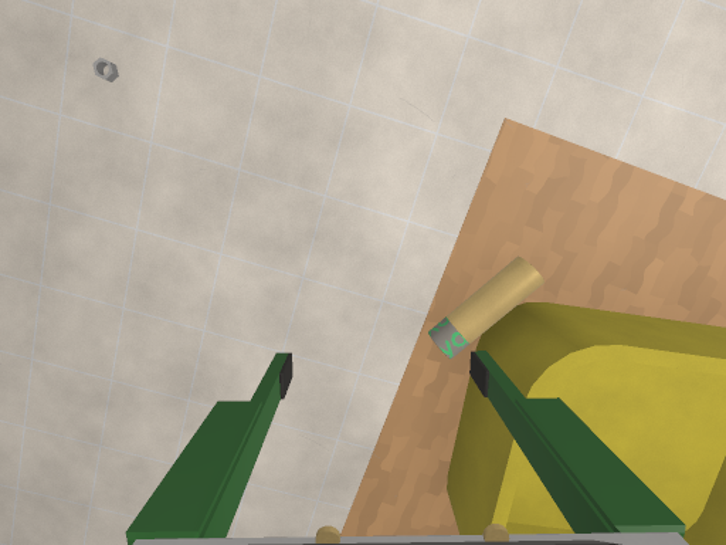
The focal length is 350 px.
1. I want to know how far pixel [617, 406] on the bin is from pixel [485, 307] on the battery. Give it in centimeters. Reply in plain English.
roughly 12.4 cm
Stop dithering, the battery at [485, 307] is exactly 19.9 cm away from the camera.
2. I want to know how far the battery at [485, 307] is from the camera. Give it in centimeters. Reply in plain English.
The camera is 19.9 cm from the battery at [485, 307].
